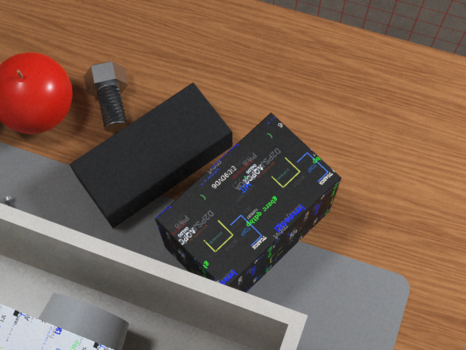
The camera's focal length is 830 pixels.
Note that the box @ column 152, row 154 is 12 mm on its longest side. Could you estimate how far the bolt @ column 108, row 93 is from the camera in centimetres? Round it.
about 70 cm
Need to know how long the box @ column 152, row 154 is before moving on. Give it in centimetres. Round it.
Roughly 12 cm. The 12 mm figure must have the wrong number or unit.
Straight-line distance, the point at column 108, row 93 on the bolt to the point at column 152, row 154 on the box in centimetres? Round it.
about 7 cm
